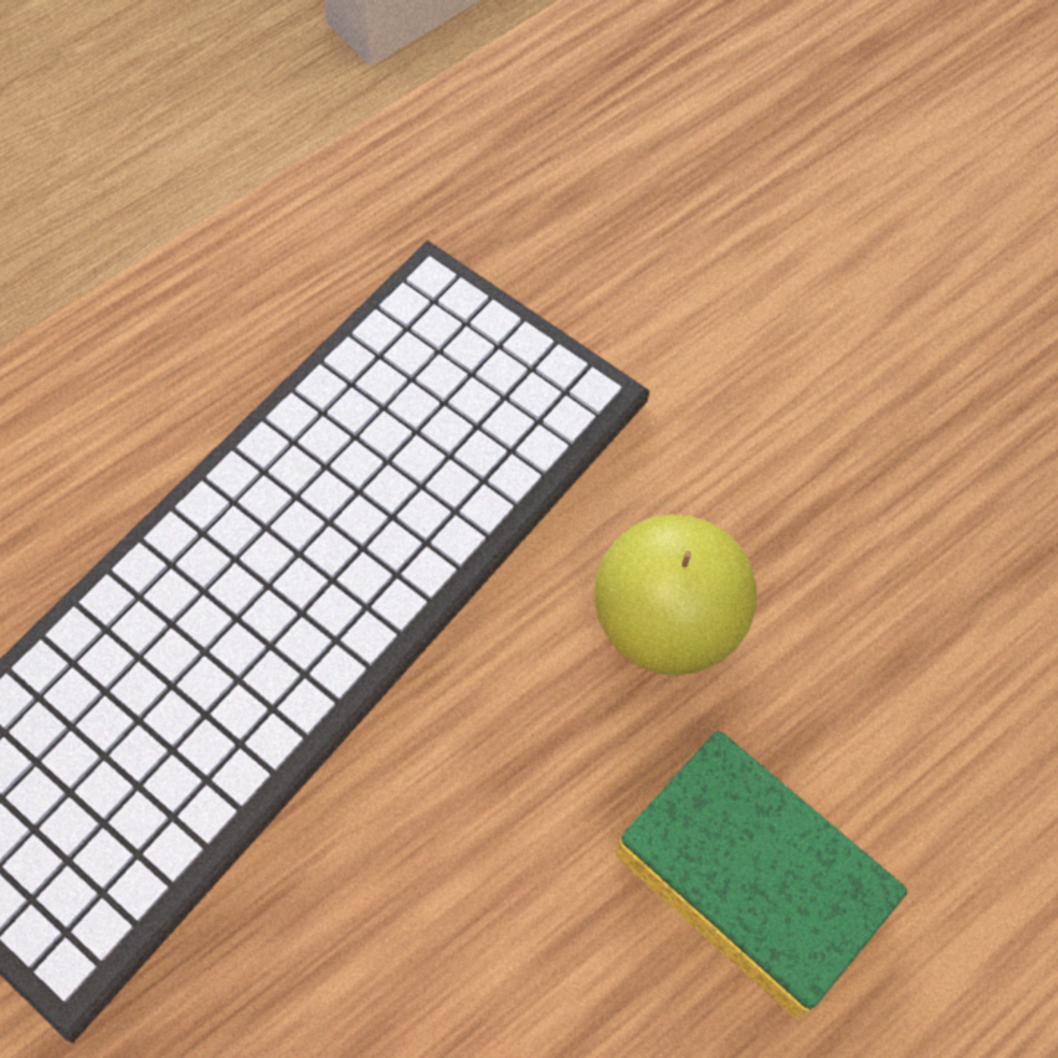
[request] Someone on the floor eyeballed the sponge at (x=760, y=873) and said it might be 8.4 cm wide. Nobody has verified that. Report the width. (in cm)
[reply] about 6.2 centimeters
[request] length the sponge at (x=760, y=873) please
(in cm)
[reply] about 9 centimeters
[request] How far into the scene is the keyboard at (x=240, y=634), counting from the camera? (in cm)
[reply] about 59 centimeters
